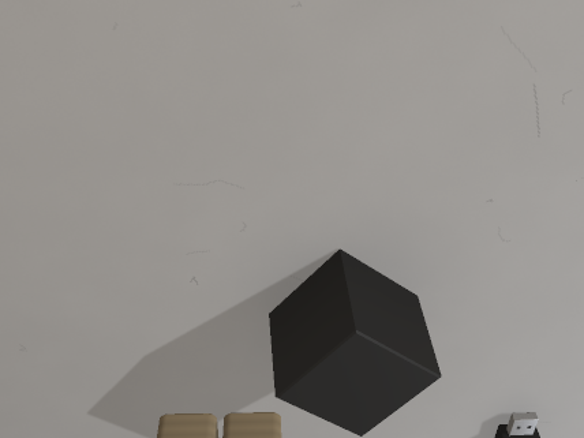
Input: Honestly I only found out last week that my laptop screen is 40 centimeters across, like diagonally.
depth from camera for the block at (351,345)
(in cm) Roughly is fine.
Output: 27 centimeters
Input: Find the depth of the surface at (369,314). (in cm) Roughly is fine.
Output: 28 centimeters
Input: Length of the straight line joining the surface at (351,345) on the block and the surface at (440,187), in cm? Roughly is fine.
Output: 7 centimeters
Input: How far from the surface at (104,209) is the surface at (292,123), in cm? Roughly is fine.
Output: 8 centimeters
